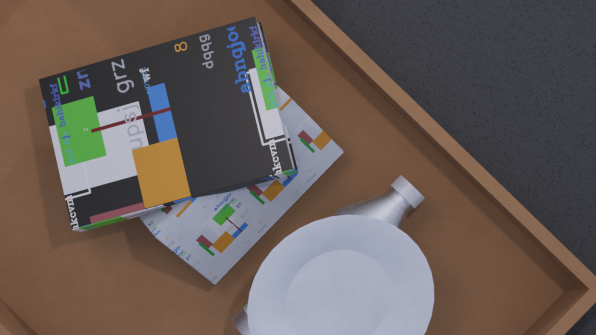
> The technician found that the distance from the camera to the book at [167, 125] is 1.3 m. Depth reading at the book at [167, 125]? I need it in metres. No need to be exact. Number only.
1.3
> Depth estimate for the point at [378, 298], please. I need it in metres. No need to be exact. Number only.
1.3
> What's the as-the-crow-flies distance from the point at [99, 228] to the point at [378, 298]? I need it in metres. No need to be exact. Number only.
0.3
